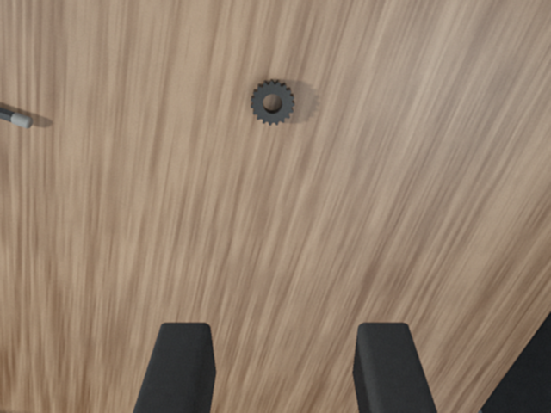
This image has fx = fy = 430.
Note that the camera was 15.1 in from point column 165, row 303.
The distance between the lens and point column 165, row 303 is 15.1 in.
